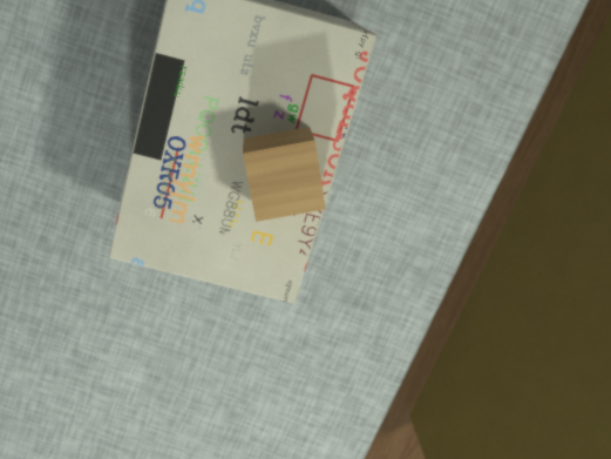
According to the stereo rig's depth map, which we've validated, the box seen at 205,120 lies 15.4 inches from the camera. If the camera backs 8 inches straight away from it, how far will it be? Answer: 23.4 inches
